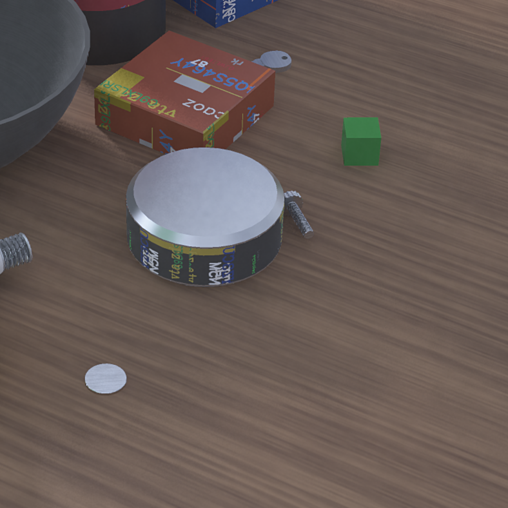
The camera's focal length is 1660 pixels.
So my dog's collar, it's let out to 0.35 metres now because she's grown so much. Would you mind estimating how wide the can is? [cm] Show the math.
Depth ≈ 87.8 cm
Opposite edges: (126, 217), (283, 217)
Span in pixels = 283 − 126 = 157 px
True span = depth × span in pixels / focal length = 87.8 × 157 / 1660 = 8.3 cm
